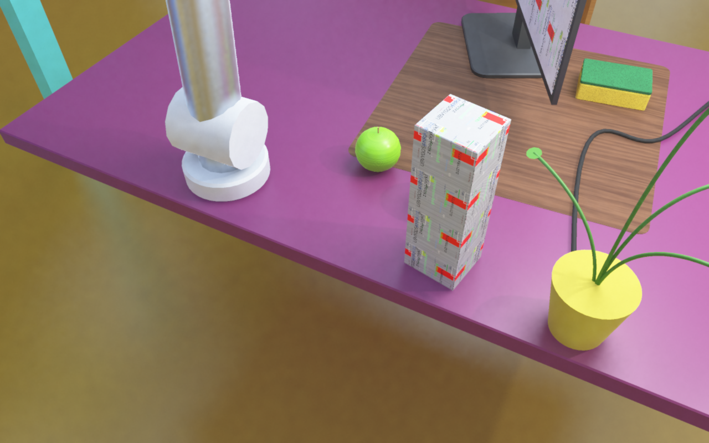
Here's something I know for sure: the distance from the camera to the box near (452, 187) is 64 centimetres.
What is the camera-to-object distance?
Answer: 64 centimetres.
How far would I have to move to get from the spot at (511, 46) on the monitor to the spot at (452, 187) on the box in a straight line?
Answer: About 59.6 centimetres.
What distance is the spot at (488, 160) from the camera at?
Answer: About 62.8 centimetres.
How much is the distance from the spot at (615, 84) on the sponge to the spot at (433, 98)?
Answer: About 29.6 centimetres.
